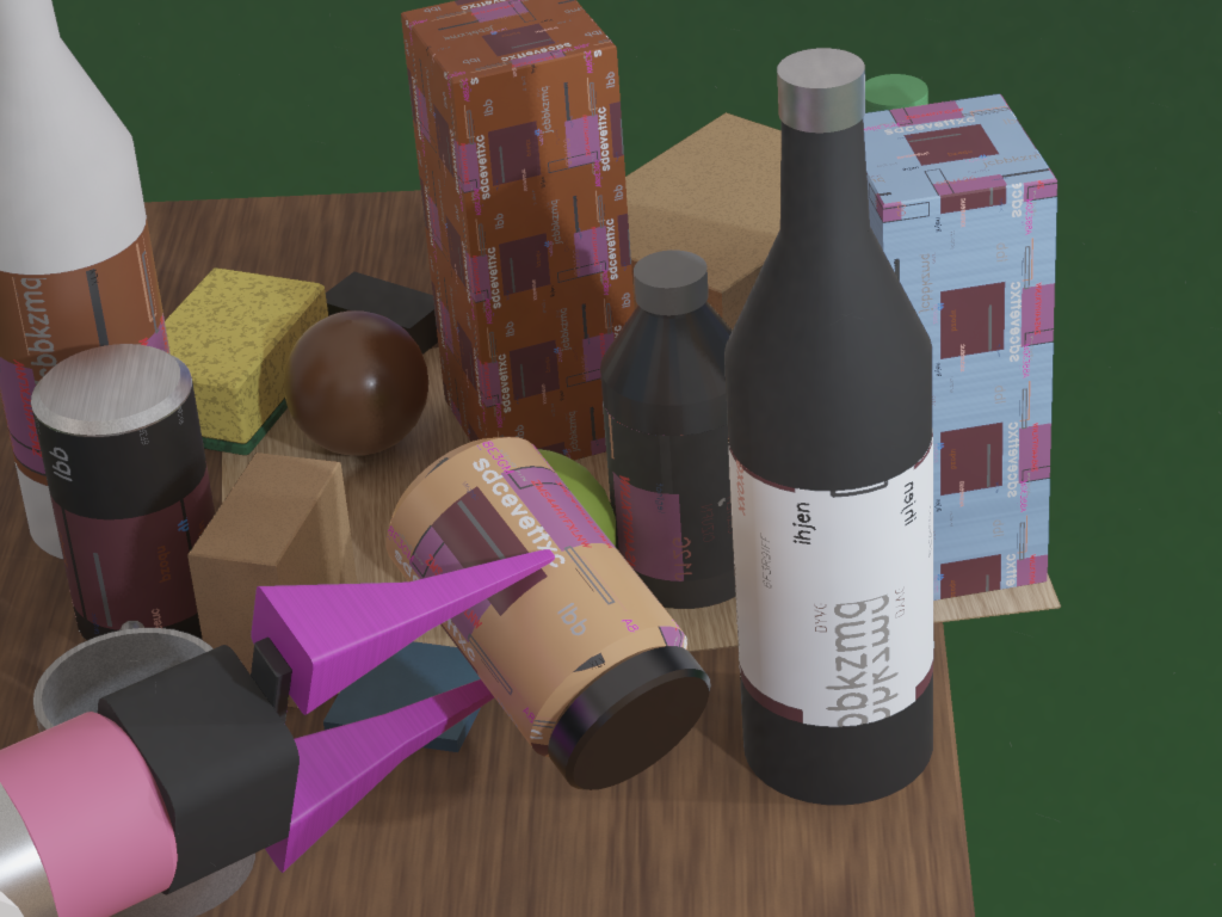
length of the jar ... 13.3 cm.
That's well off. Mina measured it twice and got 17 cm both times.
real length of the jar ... 17 cm.
